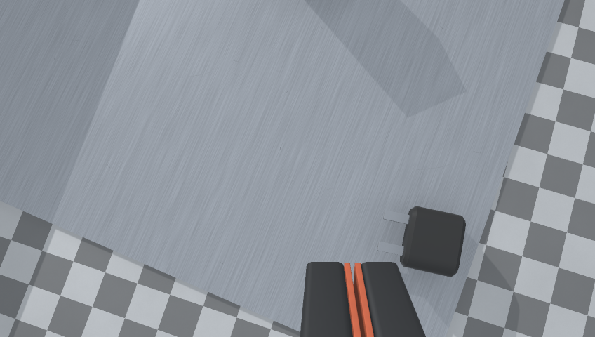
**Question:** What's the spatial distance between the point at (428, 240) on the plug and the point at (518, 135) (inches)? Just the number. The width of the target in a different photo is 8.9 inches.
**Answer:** 4.3

